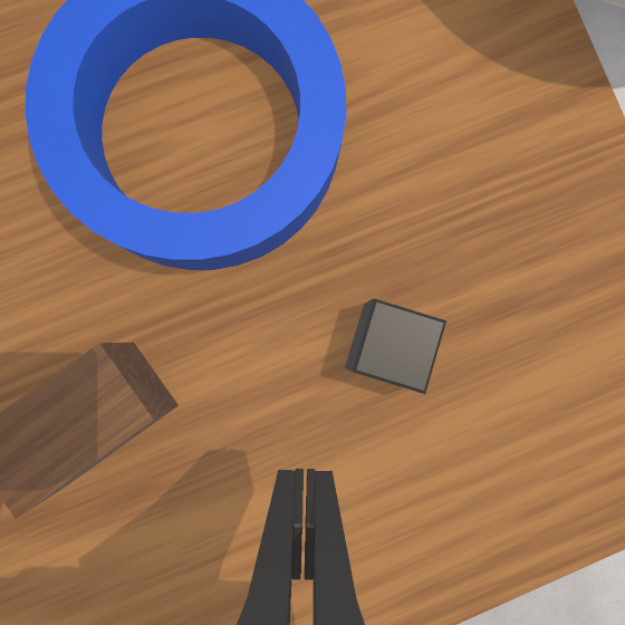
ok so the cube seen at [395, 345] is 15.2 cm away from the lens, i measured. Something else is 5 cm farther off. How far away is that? 20.2 cm
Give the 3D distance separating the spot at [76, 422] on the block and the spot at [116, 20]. 12.9 cm
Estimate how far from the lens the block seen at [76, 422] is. 14.1 cm
